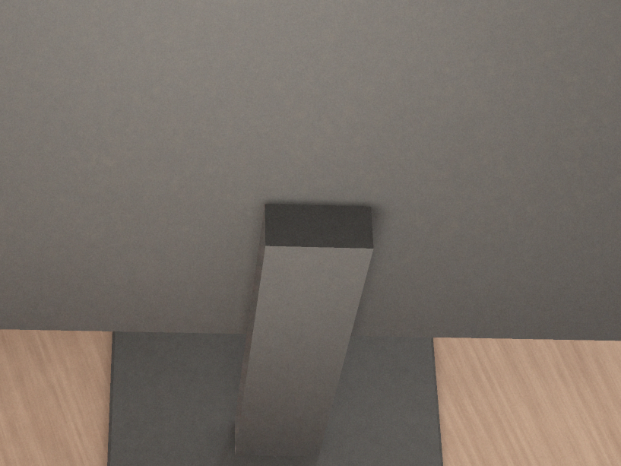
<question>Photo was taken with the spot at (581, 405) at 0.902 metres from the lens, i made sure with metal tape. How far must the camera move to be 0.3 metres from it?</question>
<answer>0.602 metres.</answer>
